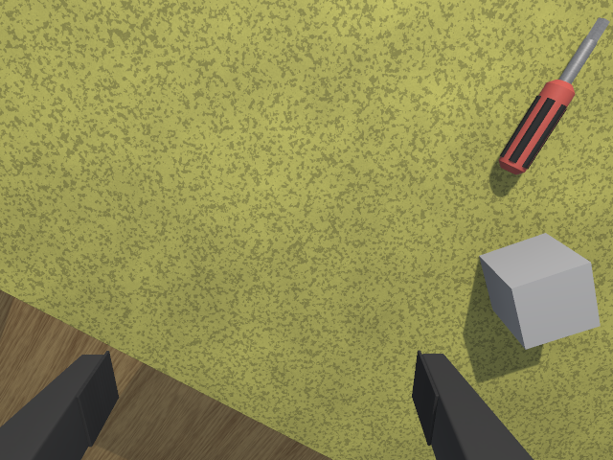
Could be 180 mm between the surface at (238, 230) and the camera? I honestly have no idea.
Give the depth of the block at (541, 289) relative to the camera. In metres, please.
0.212

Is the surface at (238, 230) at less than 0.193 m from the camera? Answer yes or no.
No.

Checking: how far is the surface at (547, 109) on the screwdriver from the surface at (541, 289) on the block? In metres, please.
0.09

